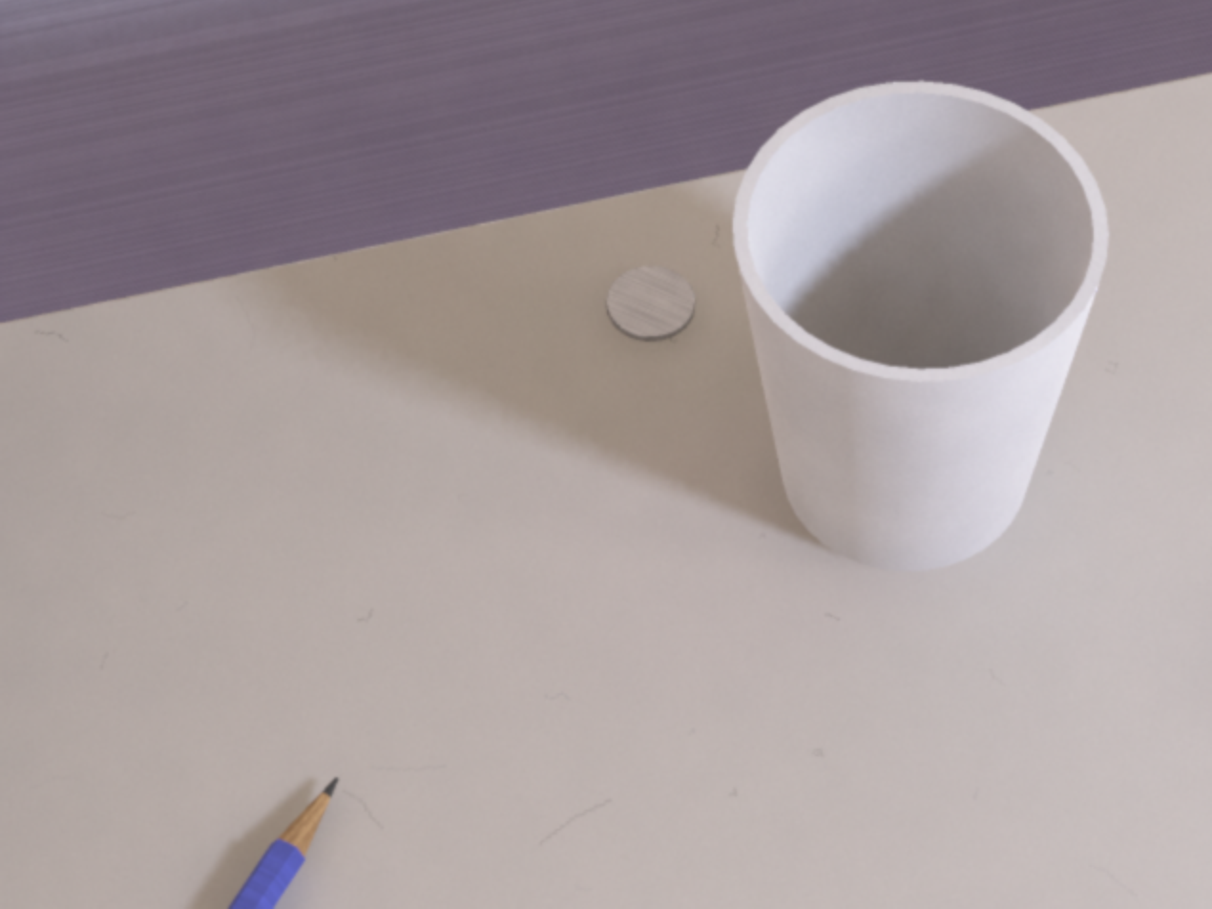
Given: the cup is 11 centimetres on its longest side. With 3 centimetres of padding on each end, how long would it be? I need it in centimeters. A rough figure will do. 17 centimetres
